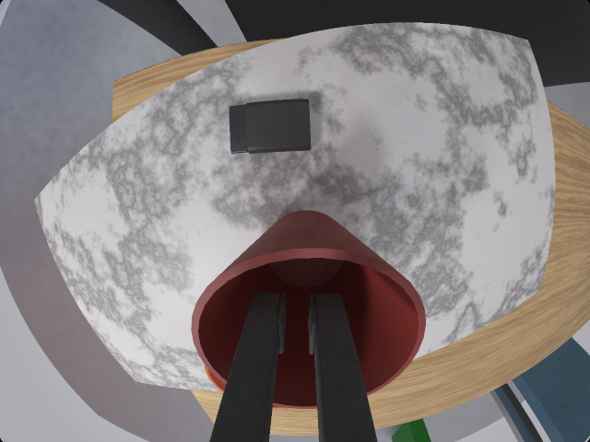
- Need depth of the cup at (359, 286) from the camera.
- 134 millimetres
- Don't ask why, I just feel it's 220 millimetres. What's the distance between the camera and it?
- 134 millimetres
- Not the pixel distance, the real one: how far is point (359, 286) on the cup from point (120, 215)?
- 209 millimetres
